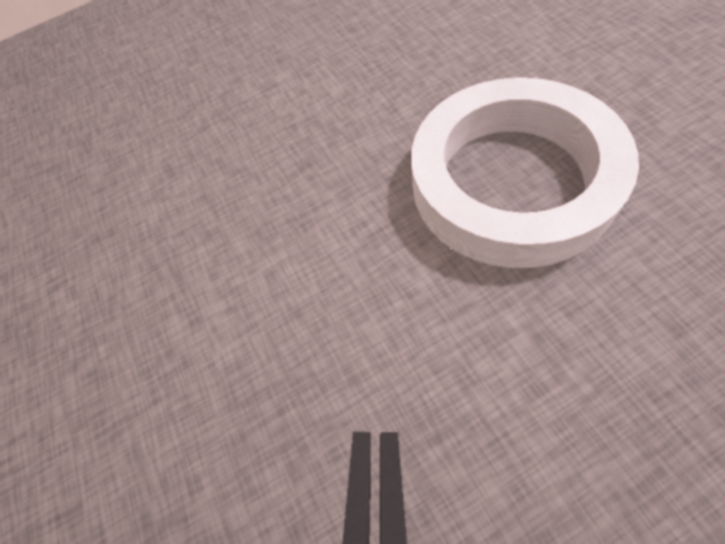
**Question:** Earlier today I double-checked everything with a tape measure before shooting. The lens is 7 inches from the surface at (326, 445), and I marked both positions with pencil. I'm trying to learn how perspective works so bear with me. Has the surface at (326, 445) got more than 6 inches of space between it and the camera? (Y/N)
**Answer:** Y

